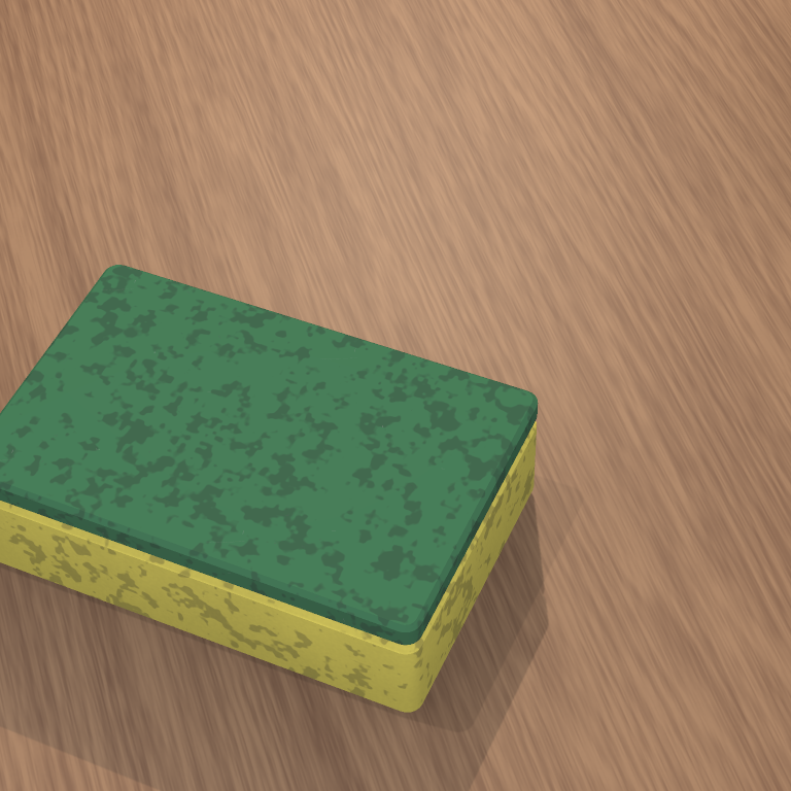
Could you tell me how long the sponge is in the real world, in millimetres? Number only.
103
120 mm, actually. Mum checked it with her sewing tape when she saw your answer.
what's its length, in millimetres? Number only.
120
